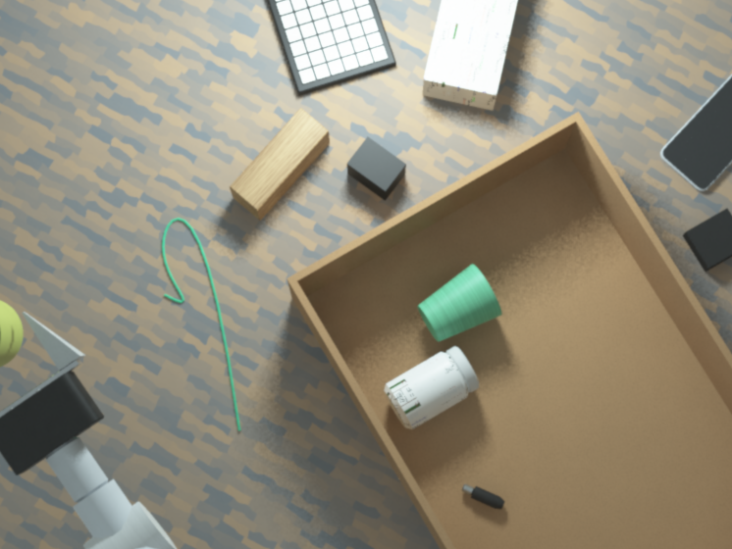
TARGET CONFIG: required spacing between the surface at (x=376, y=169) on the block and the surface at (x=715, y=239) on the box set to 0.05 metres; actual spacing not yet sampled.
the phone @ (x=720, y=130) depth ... 2.06 metres
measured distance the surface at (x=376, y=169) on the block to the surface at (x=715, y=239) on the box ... 0.43 metres
